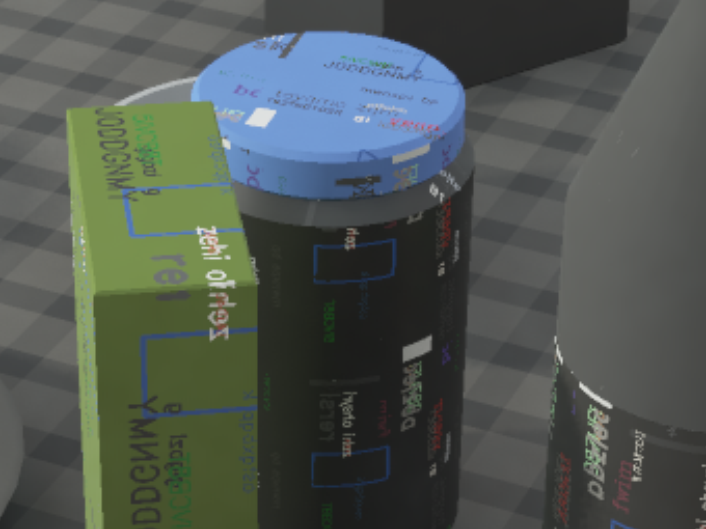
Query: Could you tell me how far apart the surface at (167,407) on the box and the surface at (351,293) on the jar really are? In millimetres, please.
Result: 114 mm
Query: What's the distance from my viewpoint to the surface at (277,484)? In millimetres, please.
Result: 760 mm
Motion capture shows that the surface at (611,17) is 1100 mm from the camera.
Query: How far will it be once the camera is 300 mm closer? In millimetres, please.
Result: 800 mm
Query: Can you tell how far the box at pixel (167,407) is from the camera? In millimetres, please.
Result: 632 mm
